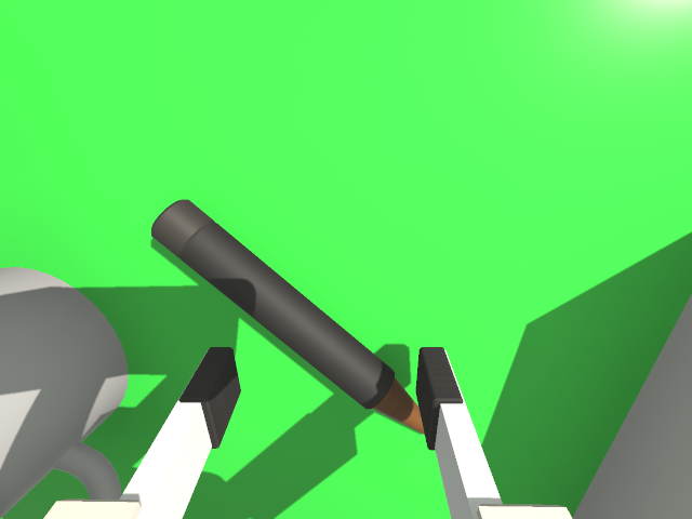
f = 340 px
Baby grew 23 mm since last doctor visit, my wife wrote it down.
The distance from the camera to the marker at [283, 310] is 112 mm.
